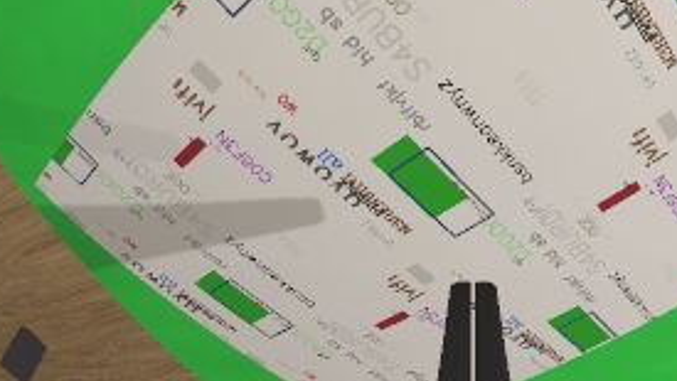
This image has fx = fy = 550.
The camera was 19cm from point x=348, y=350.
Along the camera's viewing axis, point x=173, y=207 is 16cm out.
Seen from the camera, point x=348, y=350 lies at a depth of 19cm.
